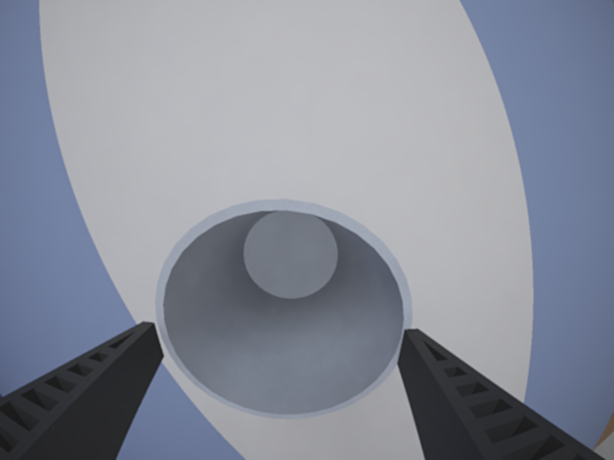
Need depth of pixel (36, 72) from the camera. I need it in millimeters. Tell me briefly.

Pixel (36, 72) has a depth from the camera of 127 mm.

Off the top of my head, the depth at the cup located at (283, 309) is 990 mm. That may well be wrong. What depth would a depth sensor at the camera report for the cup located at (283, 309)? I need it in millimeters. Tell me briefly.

The camera sees the cup located at (283, 309) at a depth of 154 mm.

